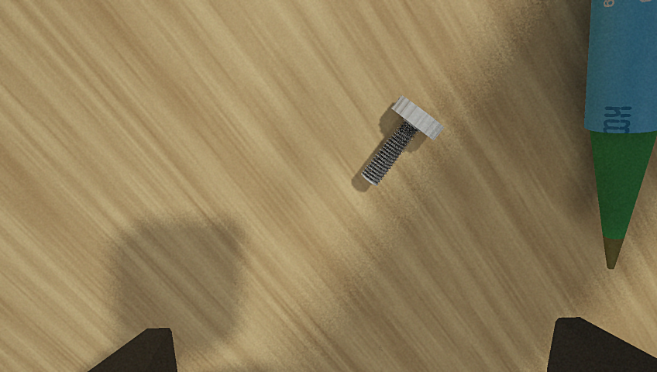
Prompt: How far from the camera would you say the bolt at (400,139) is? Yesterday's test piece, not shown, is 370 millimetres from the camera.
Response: Roughly 114 millimetres from the viewpoint.

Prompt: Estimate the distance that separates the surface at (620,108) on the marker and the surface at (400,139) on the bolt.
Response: It comes to 55 millimetres.

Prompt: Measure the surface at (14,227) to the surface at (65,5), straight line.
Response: I get 67 millimetres.

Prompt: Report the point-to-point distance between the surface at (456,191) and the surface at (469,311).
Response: Roughly 43 millimetres.

